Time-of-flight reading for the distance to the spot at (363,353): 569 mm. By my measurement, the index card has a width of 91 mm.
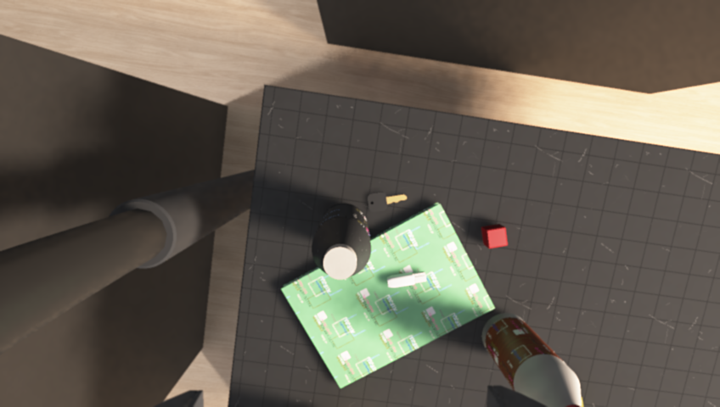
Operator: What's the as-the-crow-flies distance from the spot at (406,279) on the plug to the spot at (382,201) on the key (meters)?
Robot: 0.105 m
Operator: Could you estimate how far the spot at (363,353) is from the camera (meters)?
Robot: 0.569 m
